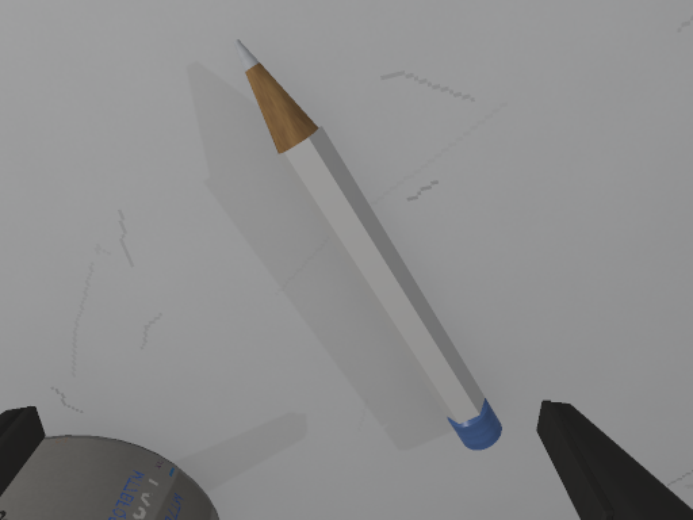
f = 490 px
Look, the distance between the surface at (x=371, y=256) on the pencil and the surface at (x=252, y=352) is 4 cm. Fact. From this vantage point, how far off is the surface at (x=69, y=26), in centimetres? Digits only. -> 8.7
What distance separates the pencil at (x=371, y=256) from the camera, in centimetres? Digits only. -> 9.4
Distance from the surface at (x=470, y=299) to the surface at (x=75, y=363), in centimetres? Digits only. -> 9.3
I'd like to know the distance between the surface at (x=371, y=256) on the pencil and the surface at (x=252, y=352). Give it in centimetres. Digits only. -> 4
